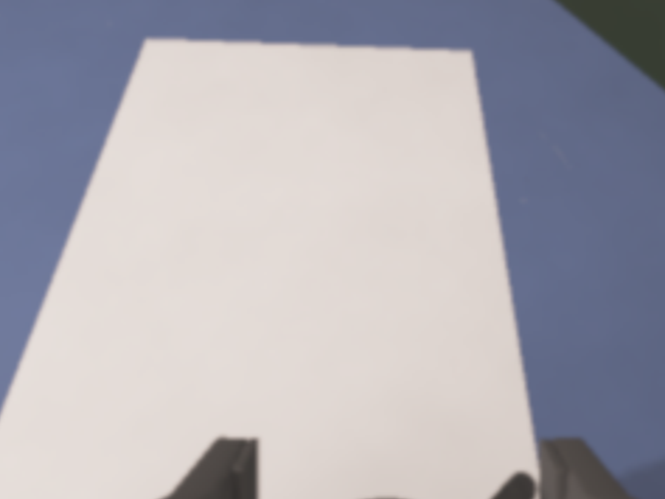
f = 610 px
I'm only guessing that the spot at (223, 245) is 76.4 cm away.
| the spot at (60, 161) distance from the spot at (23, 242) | 5.7 cm |
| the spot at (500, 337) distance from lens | 29.9 cm |
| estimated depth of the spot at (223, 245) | 33.4 cm |
